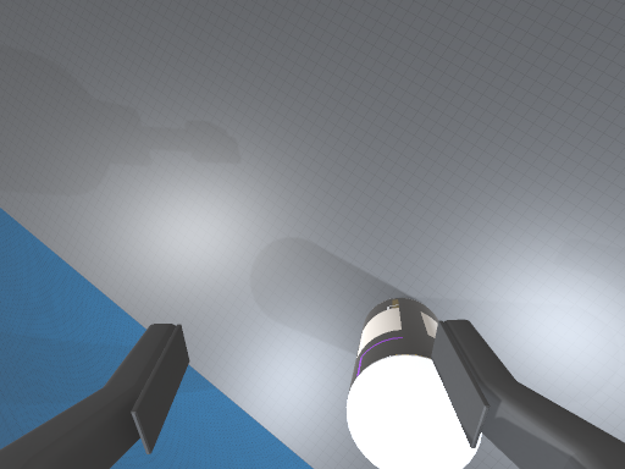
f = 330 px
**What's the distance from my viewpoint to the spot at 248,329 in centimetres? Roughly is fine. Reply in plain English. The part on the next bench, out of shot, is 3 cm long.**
Measured from the camera, the spot at 248,329 is 31 cm away.

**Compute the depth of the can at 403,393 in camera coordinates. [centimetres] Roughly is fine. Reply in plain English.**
Along the camera's viewing axis, the can at 403,393 is 16 cm out.

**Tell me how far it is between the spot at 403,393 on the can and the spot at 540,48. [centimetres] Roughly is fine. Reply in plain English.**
Straight-line distance, the spot at 403,393 on the can to the spot at 540,48: 26 cm.

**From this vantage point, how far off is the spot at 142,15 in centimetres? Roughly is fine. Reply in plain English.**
The scene depth at the spot at 142,15 is 32 cm.

